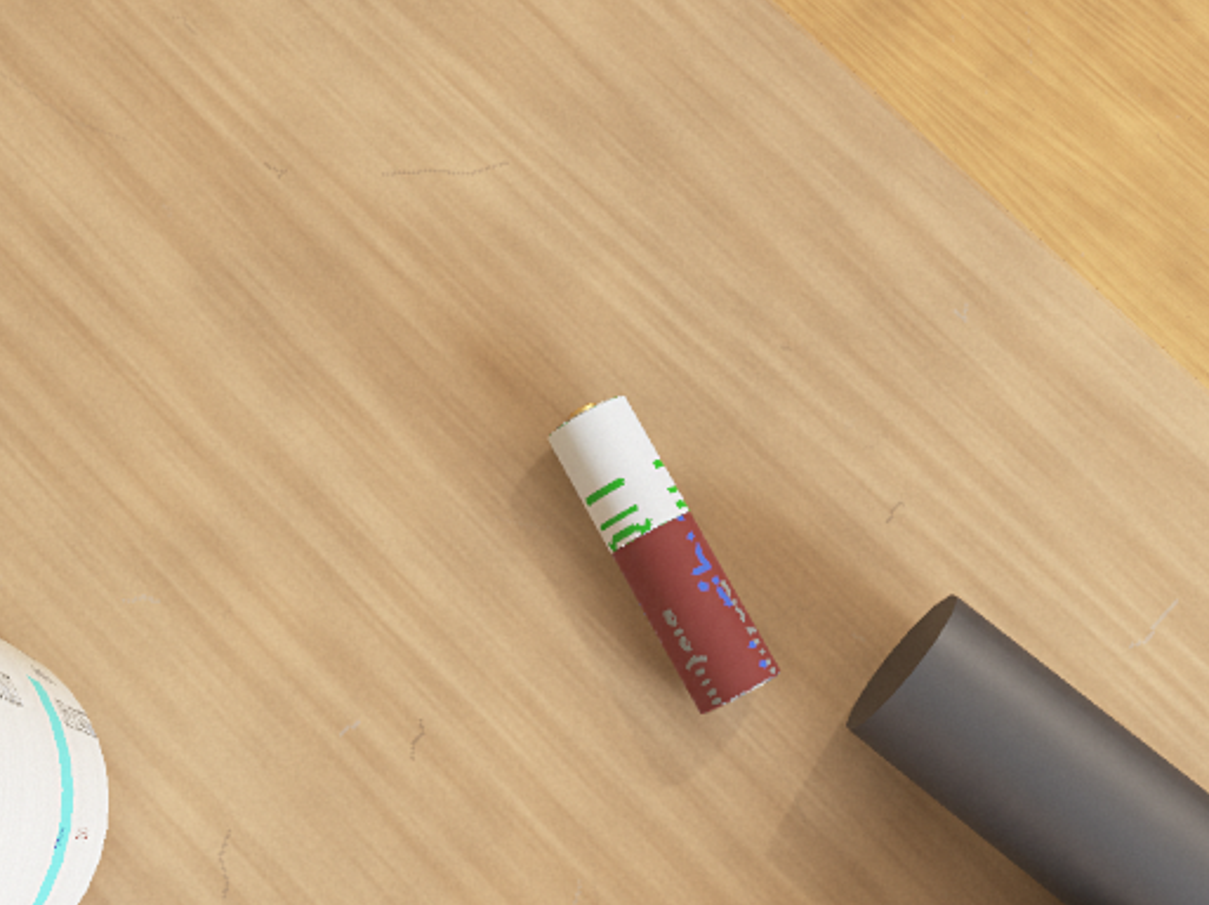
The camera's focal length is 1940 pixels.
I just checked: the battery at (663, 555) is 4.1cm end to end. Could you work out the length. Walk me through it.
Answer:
Physical size = 4.1 cm (from the question)
No estimate is needed, so the answer is 4.1 cm.
